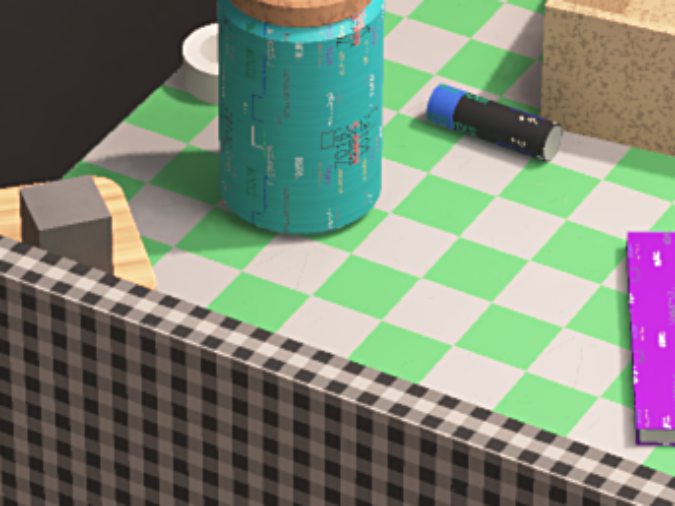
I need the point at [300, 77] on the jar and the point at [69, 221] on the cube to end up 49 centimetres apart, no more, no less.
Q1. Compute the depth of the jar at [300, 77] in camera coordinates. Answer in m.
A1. 2.14 m

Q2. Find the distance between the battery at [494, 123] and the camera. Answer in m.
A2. 2.25 m

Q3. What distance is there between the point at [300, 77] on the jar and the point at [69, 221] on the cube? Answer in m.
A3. 0.21 m

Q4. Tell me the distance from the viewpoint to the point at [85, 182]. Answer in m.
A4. 1.99 m

